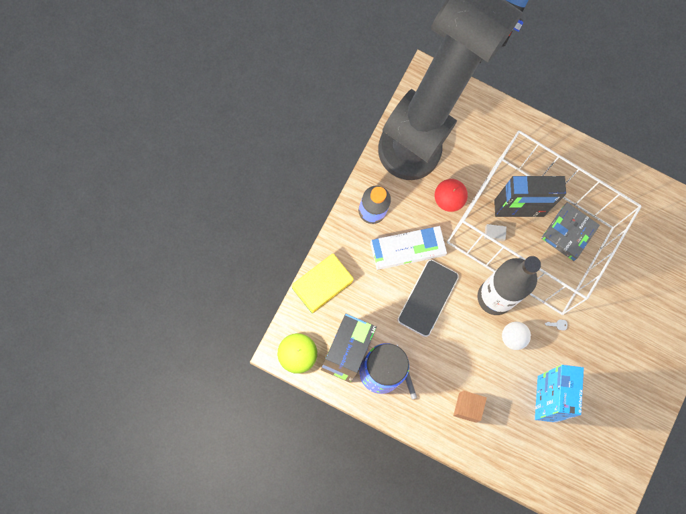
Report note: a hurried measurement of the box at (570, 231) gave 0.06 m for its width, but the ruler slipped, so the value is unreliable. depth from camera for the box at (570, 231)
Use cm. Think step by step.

Actual size ≈ 8.3 cm
Edge pixels: (553, 220), (587, 243)
Size in the image = √((587 - 553)² + (243 - 220)²) = 41 px
Focal length ≈ 1080 px
Distance = focal length · actual size / size in the image = 1080 · 8.3 / 41 = 218.6 cm
